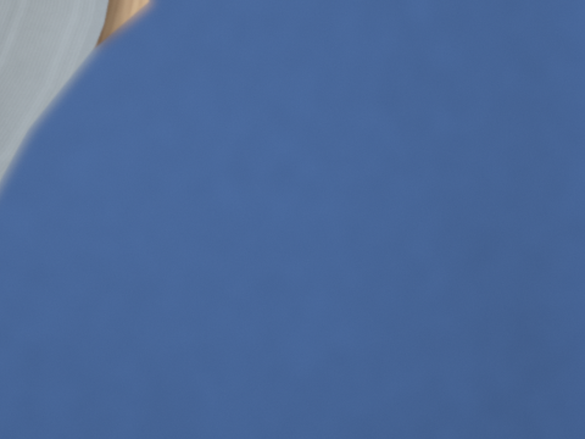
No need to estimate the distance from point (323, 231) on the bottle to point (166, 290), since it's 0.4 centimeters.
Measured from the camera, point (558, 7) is 1.3 centimeters away.
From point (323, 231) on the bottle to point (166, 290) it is 0.4 centimeters.
